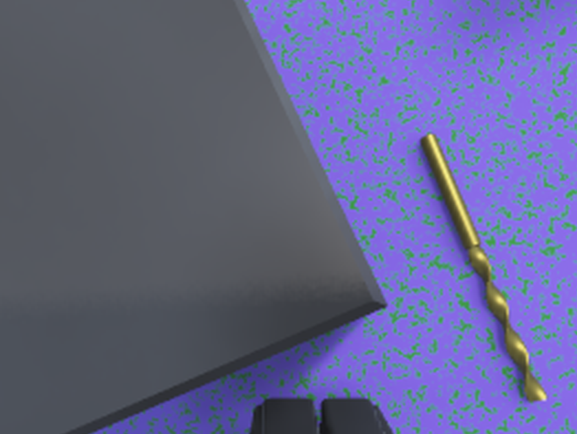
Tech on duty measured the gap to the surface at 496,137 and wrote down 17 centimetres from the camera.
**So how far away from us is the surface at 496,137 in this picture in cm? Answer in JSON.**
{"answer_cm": 17}

